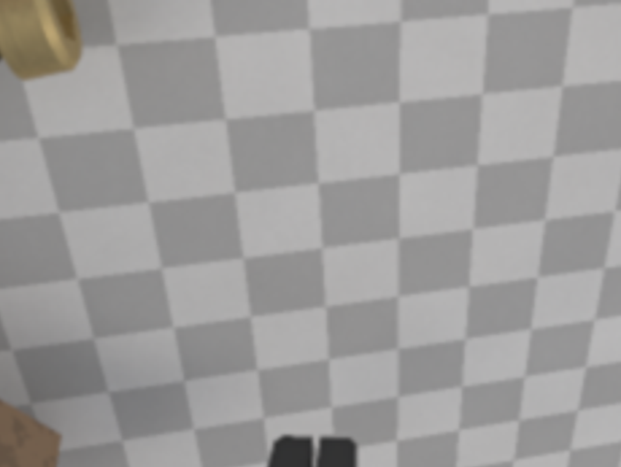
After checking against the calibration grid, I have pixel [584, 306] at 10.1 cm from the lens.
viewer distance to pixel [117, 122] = 7.8 cm
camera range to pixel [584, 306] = 10.1 cm
